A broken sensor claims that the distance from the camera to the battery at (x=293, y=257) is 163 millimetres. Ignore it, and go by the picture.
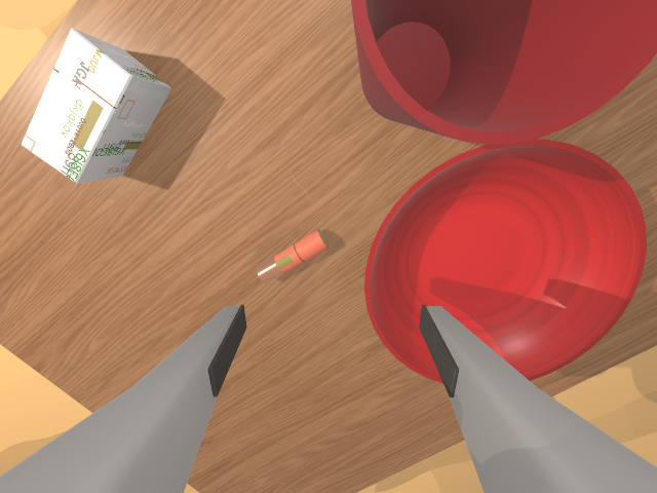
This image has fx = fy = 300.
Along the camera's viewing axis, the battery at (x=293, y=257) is 194 millimetres out.
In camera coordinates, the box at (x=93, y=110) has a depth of 146 millimetres.
